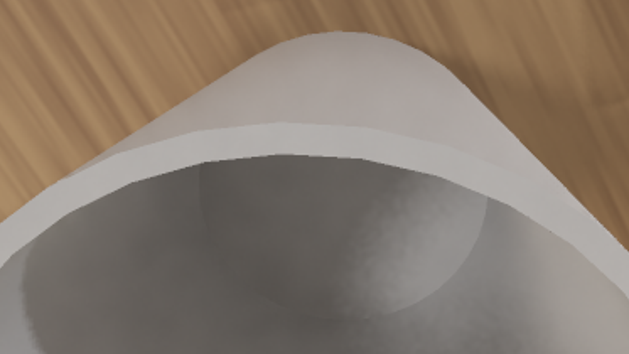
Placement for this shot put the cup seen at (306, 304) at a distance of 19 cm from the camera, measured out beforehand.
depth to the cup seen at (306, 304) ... 19 cm
